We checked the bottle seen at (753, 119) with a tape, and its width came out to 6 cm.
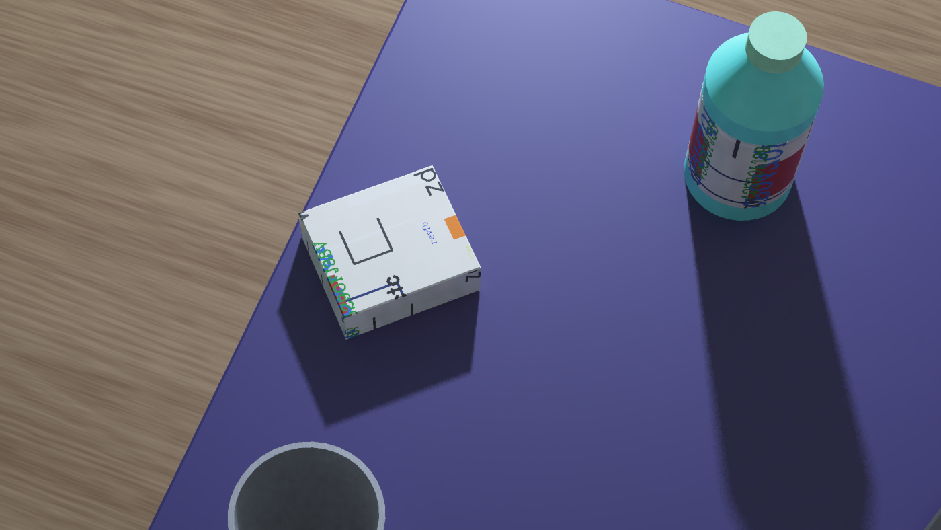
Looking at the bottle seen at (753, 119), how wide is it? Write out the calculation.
Real size ≈ 6.0 cm, as given
No estimate is needed, so the answer is 6.0 cm.
